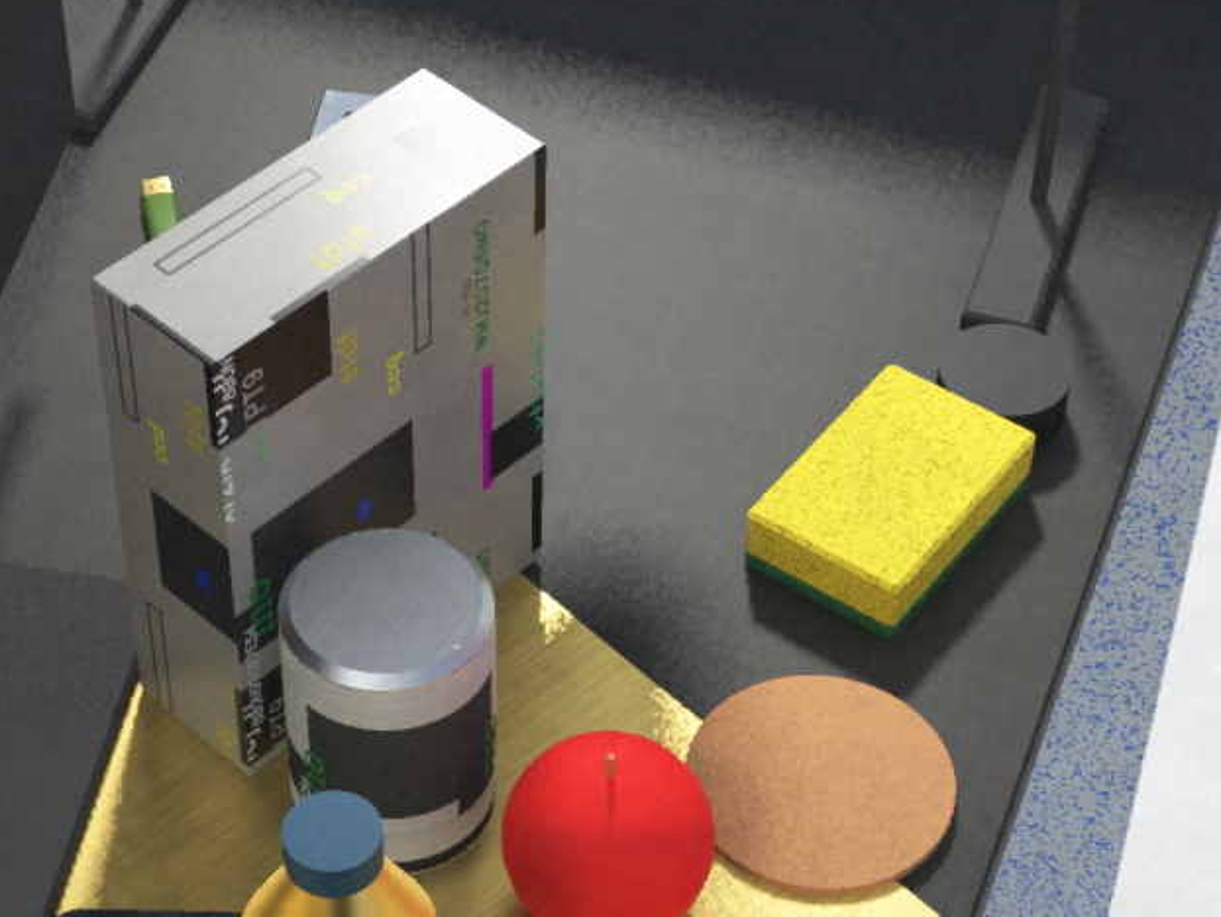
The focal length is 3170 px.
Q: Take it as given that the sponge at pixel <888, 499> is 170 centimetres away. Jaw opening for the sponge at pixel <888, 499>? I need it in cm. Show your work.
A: Depth = 170.0 cm (your figure)
Edge pixels: (821, 438), (961, 561)
Span in pixels = √((961 - 821)² + (561 - 438)²) = 186 px
Actual span = depth × span in pixels / focal length = 170.0 × 186 / 3170 = 10.0 cm
